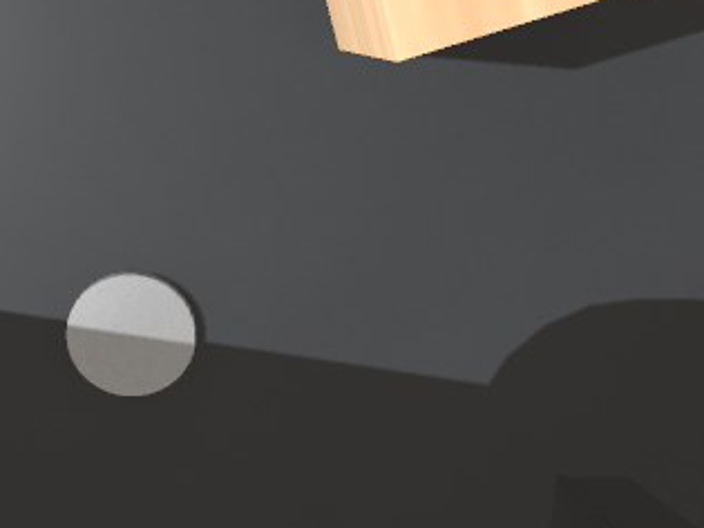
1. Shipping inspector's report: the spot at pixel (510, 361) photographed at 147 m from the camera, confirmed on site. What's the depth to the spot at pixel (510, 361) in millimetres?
Roughly 147 millimetres. The 147 m figure must have the wrong number or unit.
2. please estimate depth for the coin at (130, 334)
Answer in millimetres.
~132 millimetres
